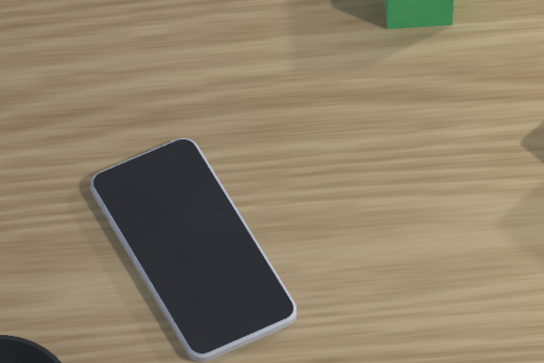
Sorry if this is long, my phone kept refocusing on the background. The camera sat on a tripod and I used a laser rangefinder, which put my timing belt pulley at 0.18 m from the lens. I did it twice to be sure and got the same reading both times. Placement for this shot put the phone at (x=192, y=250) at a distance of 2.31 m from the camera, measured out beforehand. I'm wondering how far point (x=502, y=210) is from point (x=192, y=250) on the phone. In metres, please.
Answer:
0.17 m.
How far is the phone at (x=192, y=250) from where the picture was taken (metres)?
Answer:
2.31 m.
